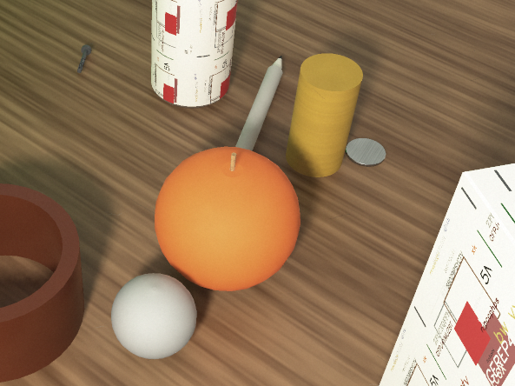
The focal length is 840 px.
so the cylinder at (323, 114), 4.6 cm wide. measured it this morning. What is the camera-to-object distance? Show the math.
Actual size = 4.6 cm (as stated)
Endpoints: (293, 108), (351, 121)
Apparent size = √((351 - 293)² + (121 - 108)²) = 59 px
Depth = focal length · actual size / apparent size = 840 · 4.6 / 59 = 65.5 cm
